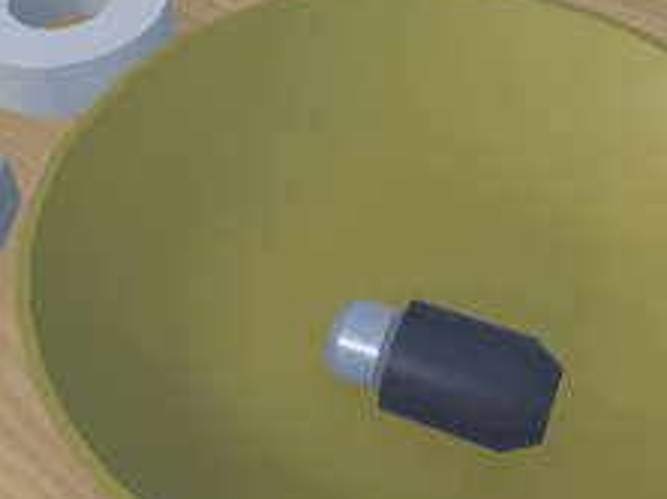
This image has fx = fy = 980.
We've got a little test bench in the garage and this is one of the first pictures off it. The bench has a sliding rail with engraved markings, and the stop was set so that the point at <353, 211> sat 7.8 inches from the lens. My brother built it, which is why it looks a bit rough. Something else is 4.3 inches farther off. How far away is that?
12.1 inches
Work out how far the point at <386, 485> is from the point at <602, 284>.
2.3 inches
